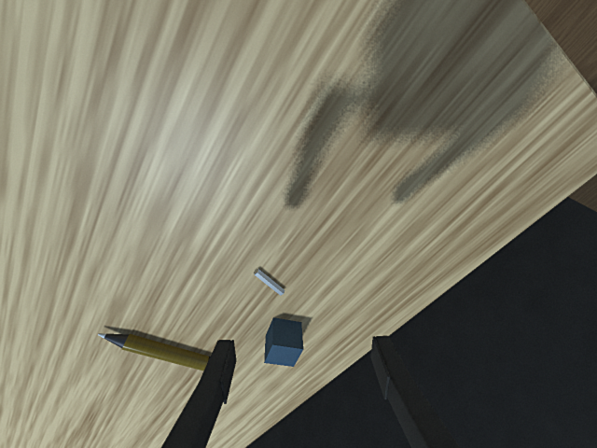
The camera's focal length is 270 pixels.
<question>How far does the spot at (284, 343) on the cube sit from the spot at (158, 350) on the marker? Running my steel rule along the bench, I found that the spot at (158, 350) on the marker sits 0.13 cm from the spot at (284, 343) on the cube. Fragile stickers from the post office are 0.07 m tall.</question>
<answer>0.13 cm can't be right. It looks like about 0.128 m.</answer>
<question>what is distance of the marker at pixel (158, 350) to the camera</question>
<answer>about 0.272 m</answer>
